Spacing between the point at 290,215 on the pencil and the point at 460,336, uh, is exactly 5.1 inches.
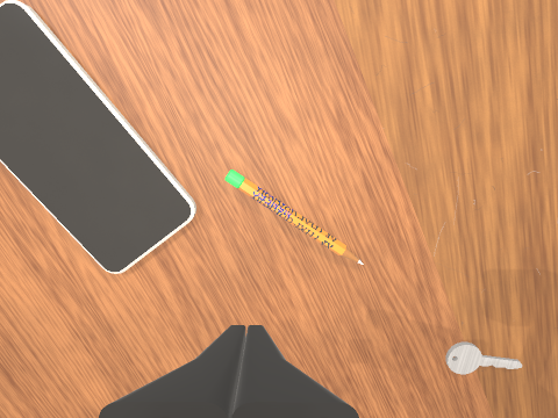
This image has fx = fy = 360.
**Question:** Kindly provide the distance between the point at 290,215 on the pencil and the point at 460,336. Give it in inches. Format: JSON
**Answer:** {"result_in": 5.1}

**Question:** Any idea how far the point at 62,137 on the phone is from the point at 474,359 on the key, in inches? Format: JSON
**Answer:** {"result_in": 10.3}

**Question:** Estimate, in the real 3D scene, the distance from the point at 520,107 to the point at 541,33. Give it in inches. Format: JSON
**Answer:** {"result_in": 1.4}

